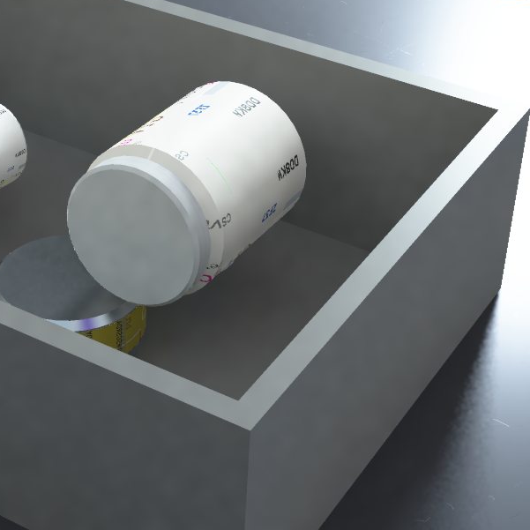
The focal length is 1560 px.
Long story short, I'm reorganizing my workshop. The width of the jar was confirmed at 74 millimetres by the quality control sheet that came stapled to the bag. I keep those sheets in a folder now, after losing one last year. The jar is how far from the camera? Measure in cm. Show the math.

Real size ≈ 7.4 cm (as stated)
Opposite edges: (141, 127), (233, 258)
Size in the image = √((233 − 141)² + (258 − 127)²) = 160 px
Distance = focal length × real size ÷ size in the image = 1560 × 7.4 ÷ 160 = 72.2 cm
